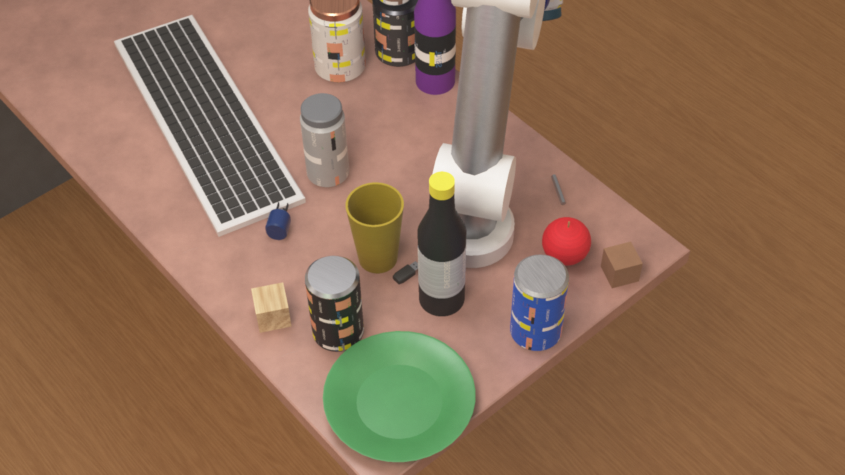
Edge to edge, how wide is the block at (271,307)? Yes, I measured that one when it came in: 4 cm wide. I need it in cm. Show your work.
Physical size ≈ 4.0 cm (from the question)
No estimate is needed, so the answer is 4.0 cm.
